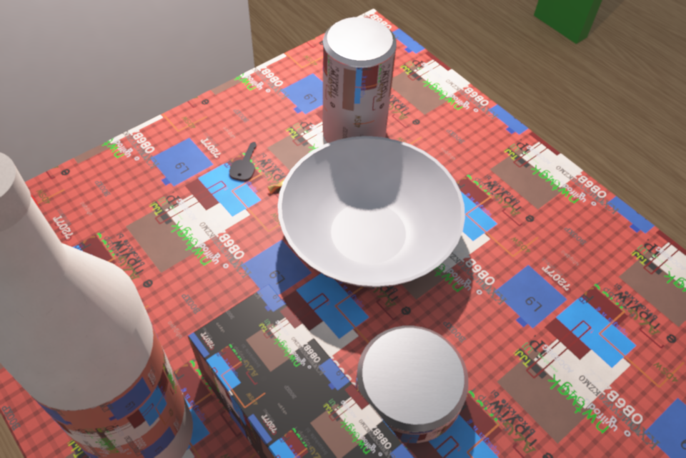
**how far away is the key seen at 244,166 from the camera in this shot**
0.655 meters.

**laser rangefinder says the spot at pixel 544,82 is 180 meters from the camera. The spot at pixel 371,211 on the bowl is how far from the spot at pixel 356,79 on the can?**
0.124 meters.

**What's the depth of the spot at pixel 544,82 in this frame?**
I think there's been a mix-up: it looks like 1.94 meters, not 180 meters.

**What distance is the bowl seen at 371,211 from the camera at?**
0.627 meters.

